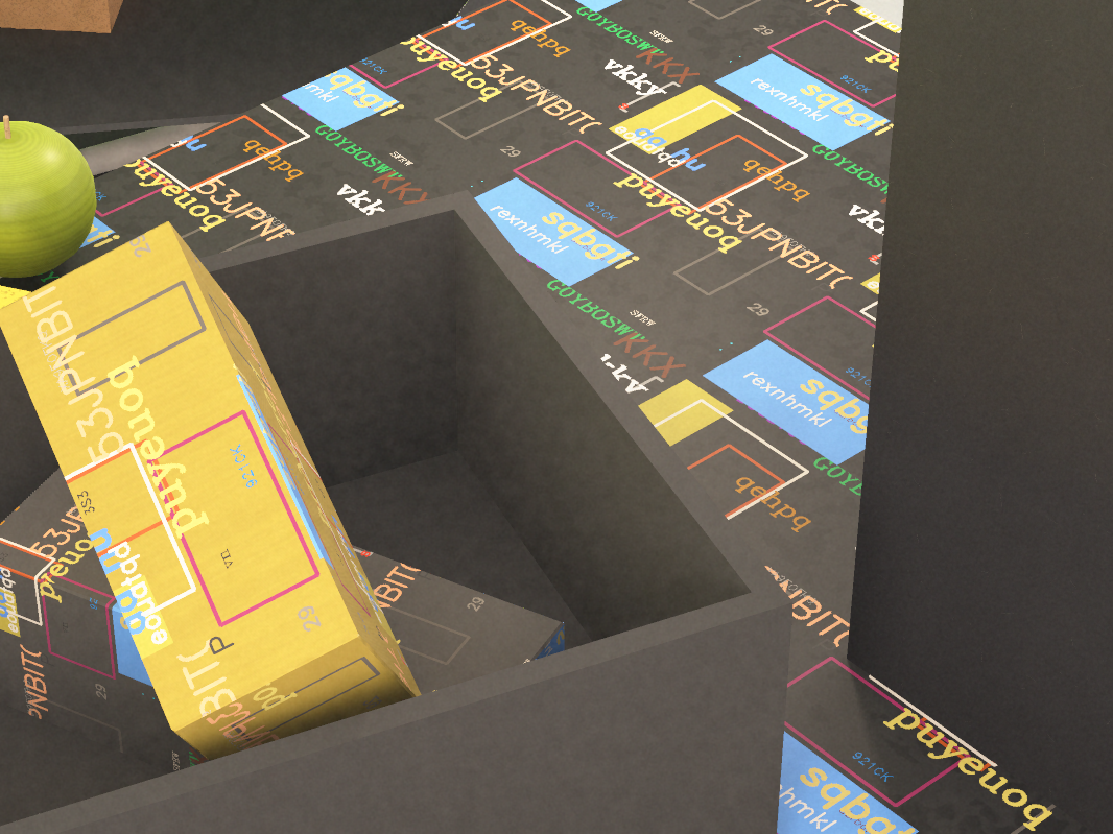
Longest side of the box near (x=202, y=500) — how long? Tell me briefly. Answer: 0.168 m or so.
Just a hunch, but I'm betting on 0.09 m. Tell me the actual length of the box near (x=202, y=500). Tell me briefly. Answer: close to 0.168 m
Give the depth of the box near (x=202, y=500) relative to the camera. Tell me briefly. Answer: Roughly 0.993 m.
